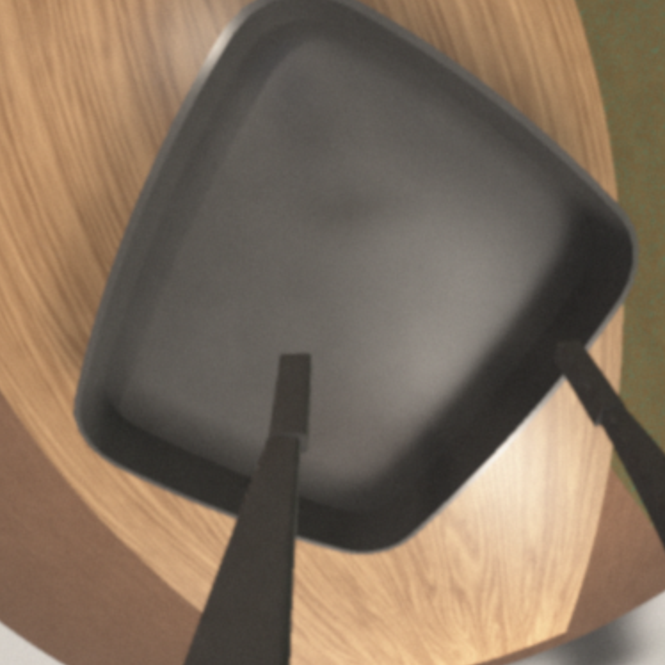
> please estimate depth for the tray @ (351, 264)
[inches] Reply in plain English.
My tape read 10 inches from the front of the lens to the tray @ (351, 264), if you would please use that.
Seen from the camera, the tray @ (351, 264) lies at a depth of 10 inches.
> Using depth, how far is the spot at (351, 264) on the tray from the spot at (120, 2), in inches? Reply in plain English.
A straight line from the spot at (351, 264) on the tray to the spot at (120, 2) would be 9 inches long.
